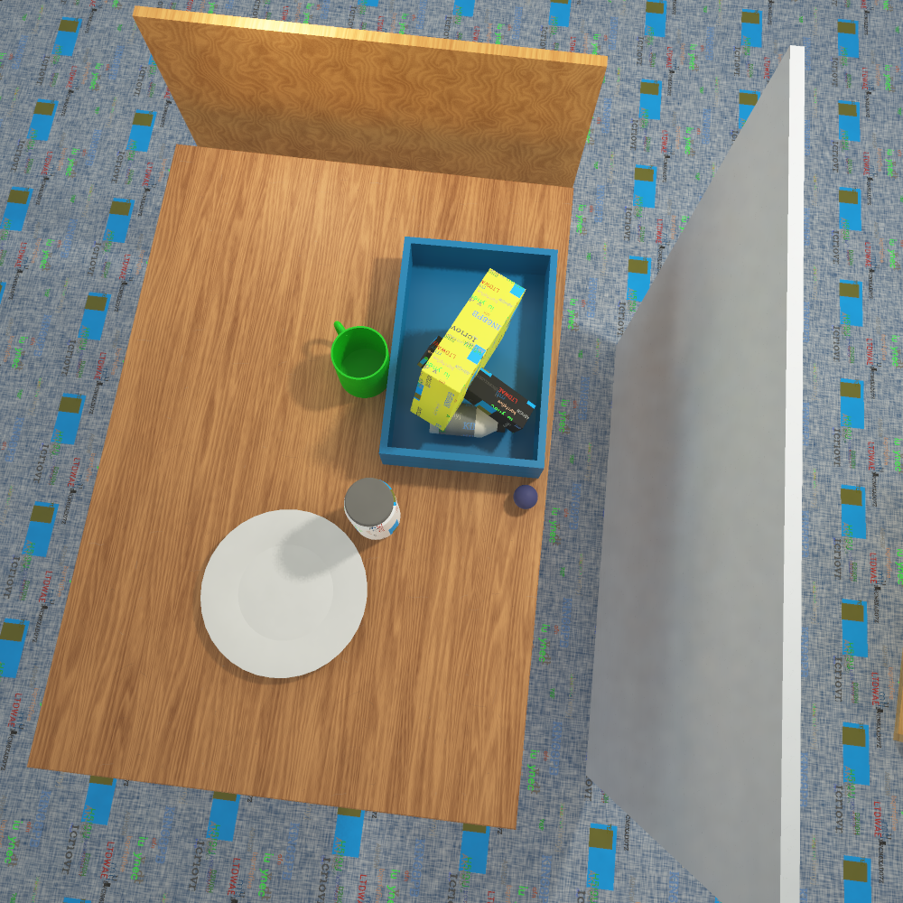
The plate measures 26.1 centimetres across.
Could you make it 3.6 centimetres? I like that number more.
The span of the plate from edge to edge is 26.1 centimetres.
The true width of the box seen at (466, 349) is 6.9 centimetres.
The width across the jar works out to 7.4 centimetres.
